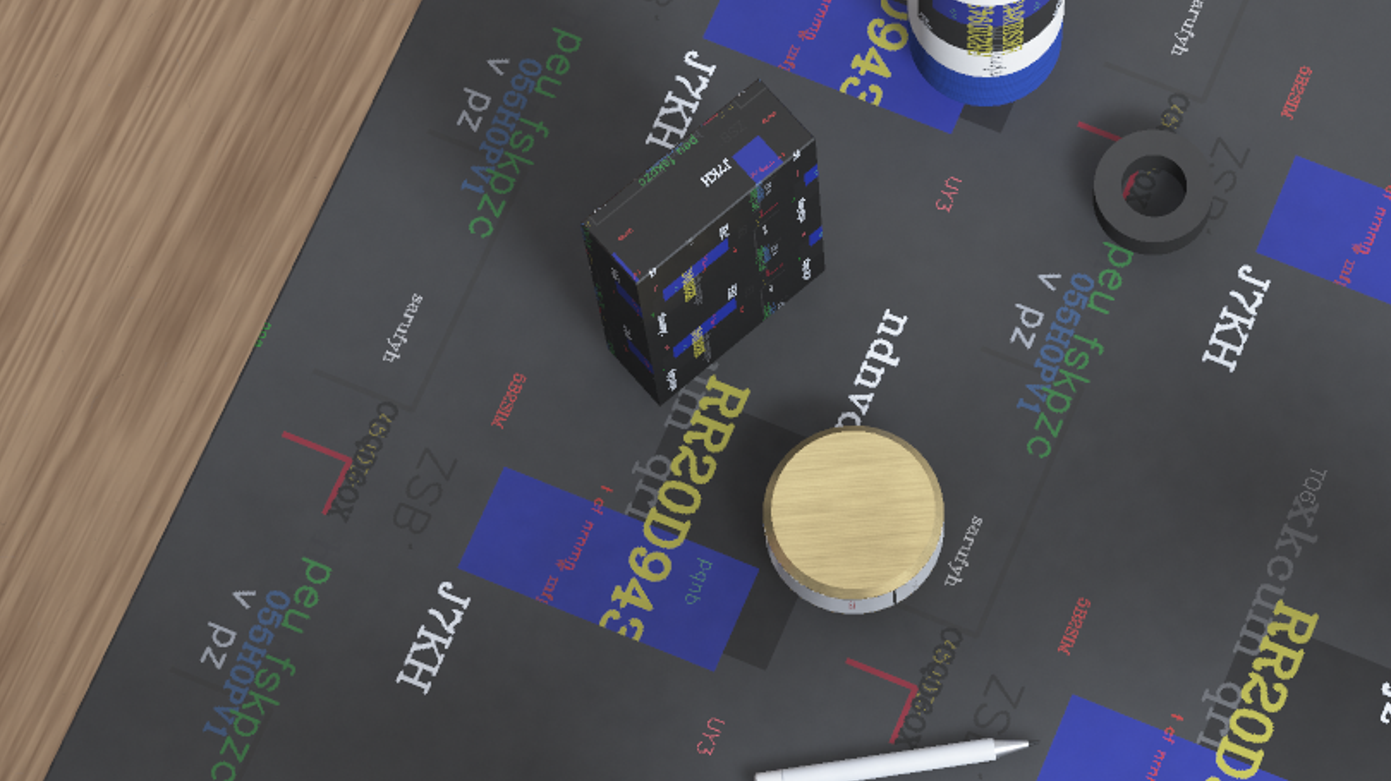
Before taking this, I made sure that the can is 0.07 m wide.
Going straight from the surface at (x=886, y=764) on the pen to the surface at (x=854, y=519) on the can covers 0.1 m.
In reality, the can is 0.07 m wide.
